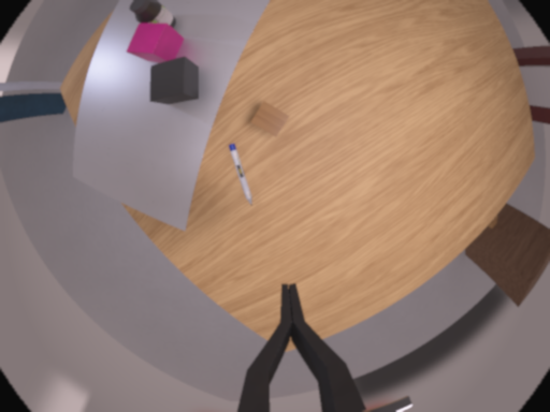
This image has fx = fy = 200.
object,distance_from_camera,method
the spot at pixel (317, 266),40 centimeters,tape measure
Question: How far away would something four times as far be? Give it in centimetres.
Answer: 160 cm

